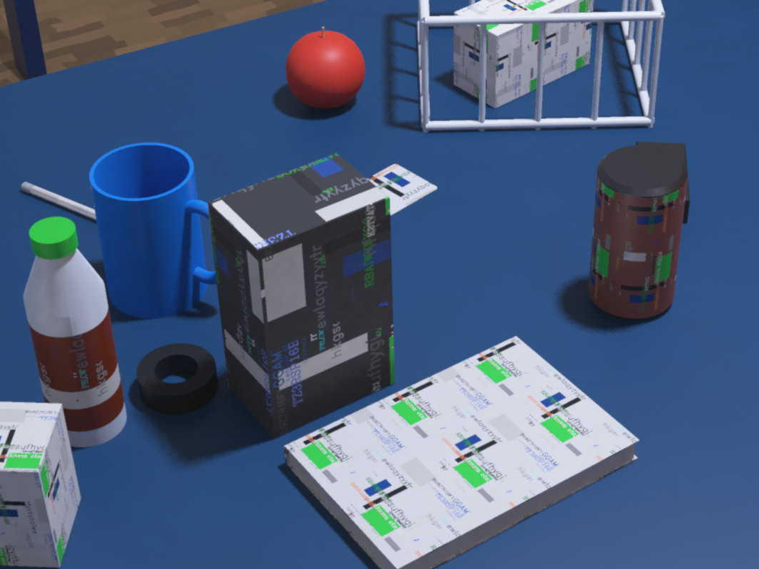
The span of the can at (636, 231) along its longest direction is 134 millimetres.
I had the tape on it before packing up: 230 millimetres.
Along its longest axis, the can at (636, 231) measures 230 millimetres.
